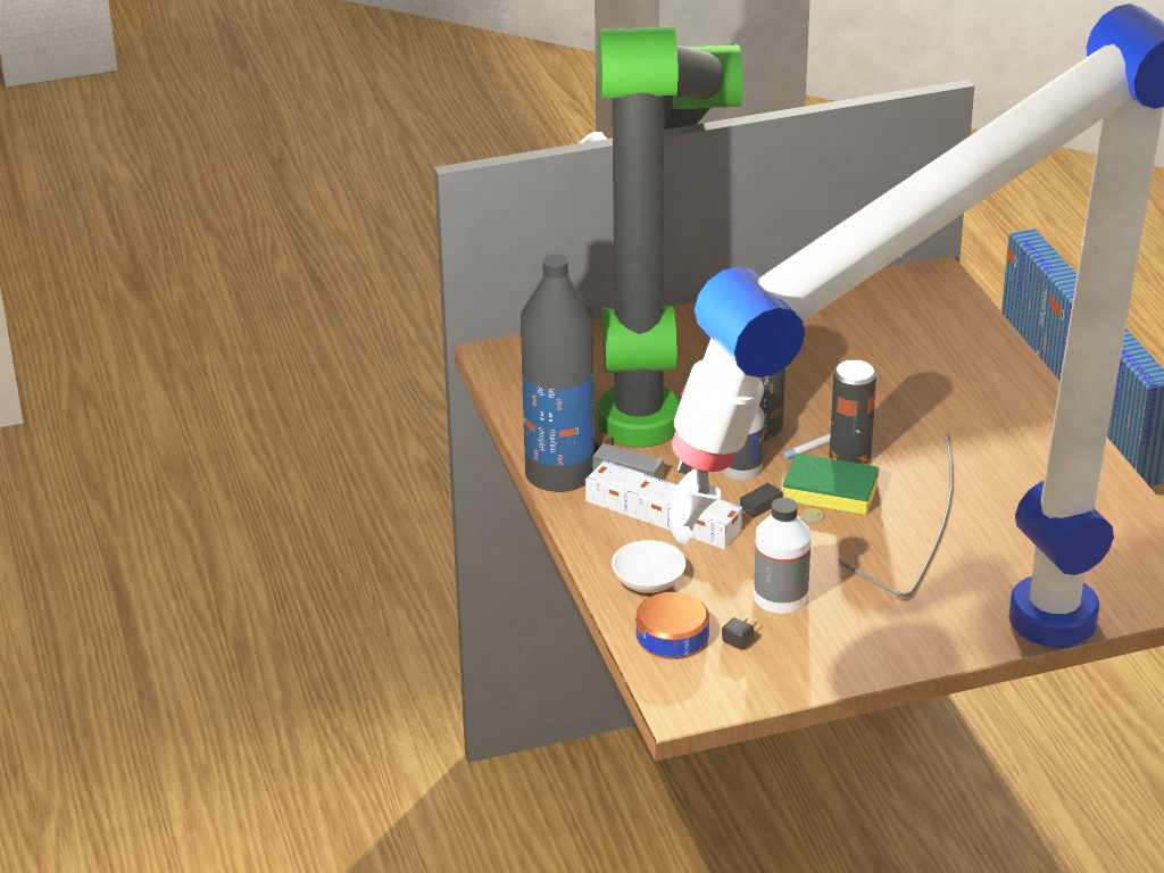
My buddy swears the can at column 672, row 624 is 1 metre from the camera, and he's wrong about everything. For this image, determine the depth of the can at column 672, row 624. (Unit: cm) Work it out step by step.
True size ≈ 8.3 cm
Opposite edges: (635, 625), (708, 625)
Apparent size = 708 - 635 = 73 px
Focal length ≈ 2550 px
Distance from the camera = focal length × true size / apparent size = 2550 × 8.3 / 73 = 289.9 cm
